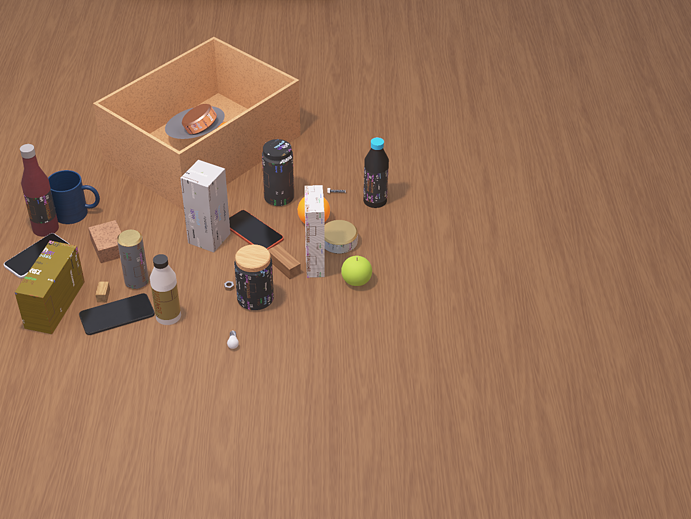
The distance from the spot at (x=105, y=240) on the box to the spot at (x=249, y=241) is 0.32 metres.
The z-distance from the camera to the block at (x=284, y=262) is 2.4 metres.
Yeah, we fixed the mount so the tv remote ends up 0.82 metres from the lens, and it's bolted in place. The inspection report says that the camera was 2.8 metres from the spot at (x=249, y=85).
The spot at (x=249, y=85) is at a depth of 2.8 metres.
